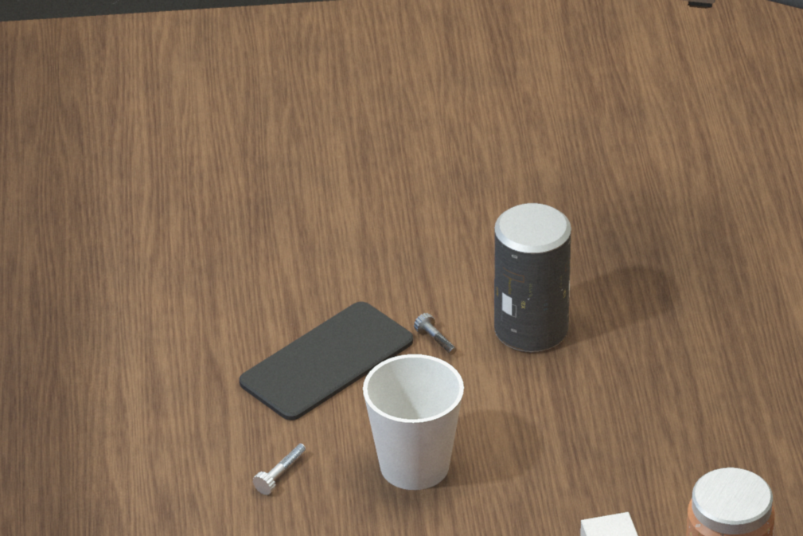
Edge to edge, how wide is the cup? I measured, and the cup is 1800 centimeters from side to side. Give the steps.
1800 centimeters can't be right, so I'll go by the picture.
Depth ≈ 256.9 cm
Edges: (370, 422), (457, 422)
Span in pixels = 457 - 370 = 87 px
Focal length ≈ 3110 px
Actual span = depth * span in pixels / focal length = 256.9 * 87 / 3110 = 7.2 cm
